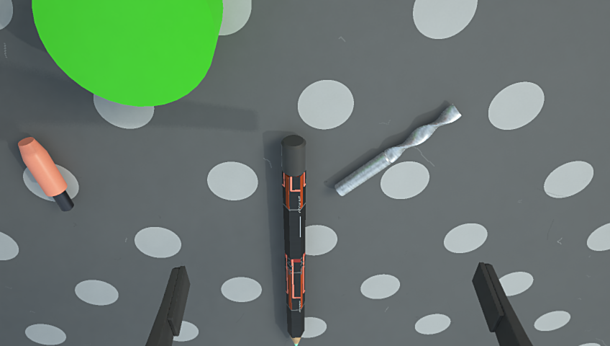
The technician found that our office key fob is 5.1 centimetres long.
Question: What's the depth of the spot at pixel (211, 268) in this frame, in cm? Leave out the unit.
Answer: 22.8

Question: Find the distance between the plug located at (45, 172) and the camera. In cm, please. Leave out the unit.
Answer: 17.5

